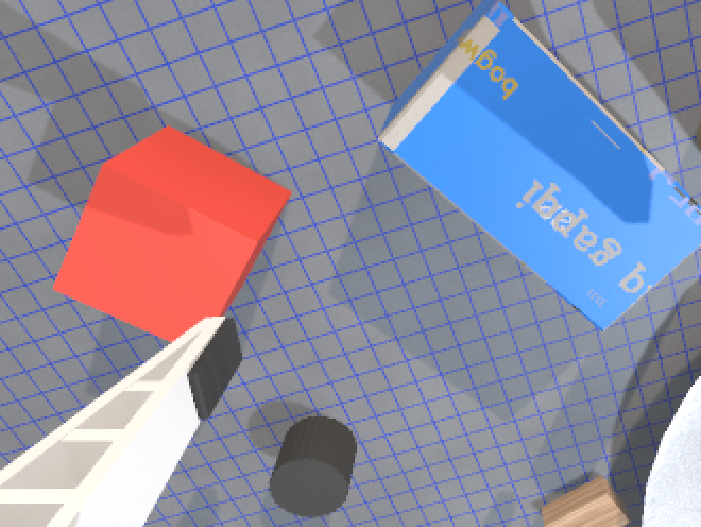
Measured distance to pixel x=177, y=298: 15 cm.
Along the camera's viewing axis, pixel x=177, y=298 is 15 cm out.
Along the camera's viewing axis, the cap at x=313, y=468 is 18 cm out.
